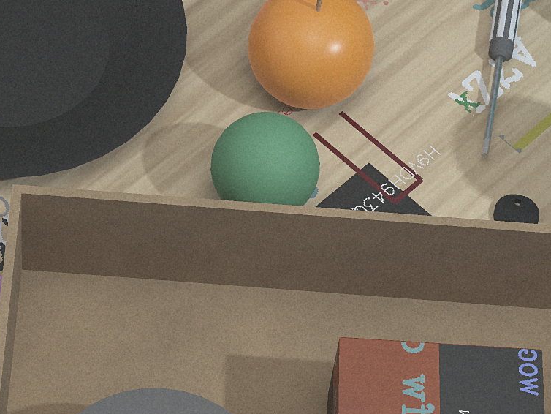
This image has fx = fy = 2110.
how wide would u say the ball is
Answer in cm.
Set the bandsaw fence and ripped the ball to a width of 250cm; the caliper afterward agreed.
About 5.5cm, going by the photo. Is 250cm a typo?
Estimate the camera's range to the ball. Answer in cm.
106.8cm
